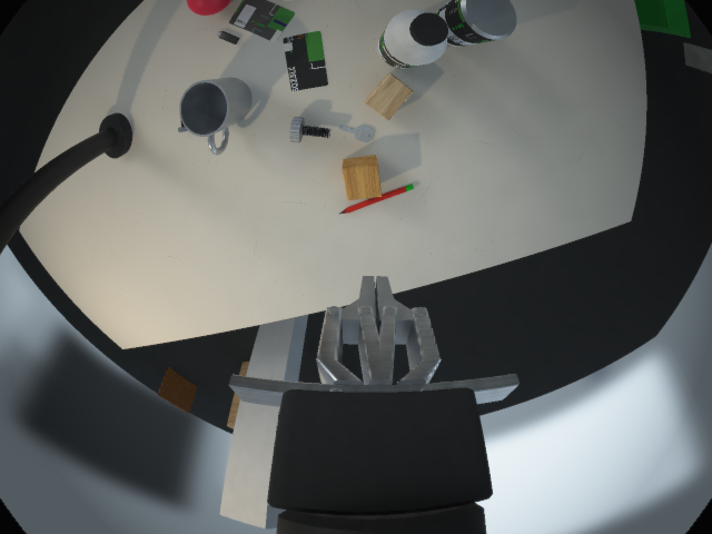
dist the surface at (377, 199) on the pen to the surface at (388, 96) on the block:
172 mm.
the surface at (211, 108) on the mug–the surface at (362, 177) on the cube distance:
265 mm.
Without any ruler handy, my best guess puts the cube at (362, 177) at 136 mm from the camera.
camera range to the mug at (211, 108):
316 mm.
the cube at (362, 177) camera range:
356 mm.
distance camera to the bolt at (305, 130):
334 mm.
